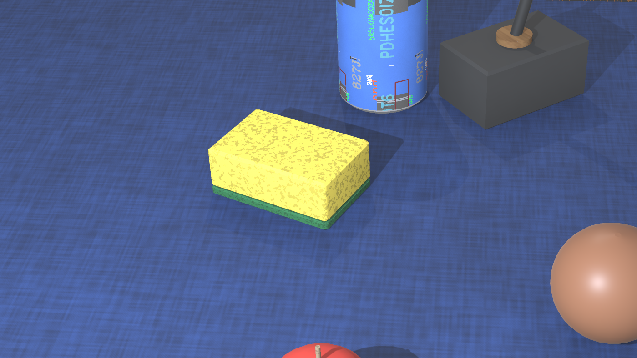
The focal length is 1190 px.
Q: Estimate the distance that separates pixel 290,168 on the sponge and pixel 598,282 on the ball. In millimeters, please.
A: Looks like 219mm.
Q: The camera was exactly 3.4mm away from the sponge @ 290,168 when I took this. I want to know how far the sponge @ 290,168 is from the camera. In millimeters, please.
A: About 755mm, going by the photo. Is 3.4mm a typo?
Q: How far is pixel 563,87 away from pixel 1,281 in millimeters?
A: About 418mm, straight-line.
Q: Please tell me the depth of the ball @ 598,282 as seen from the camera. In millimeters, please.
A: Roughly 624mm.
